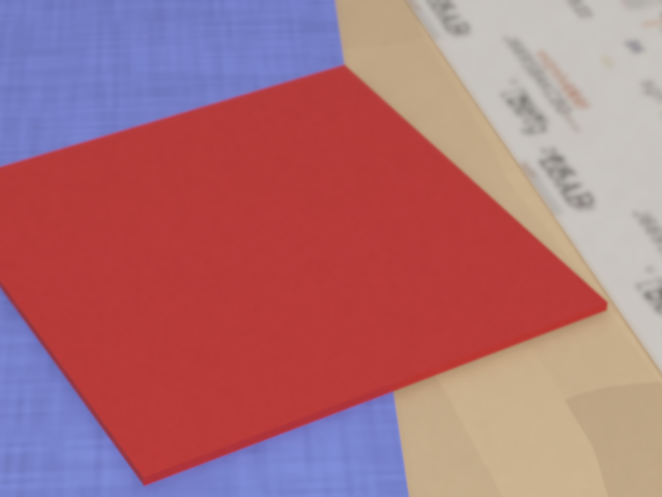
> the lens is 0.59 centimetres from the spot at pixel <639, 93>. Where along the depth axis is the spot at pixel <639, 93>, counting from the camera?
It looks closer to 181 centimetres, so I'd double-check that 0.59 centimetres.
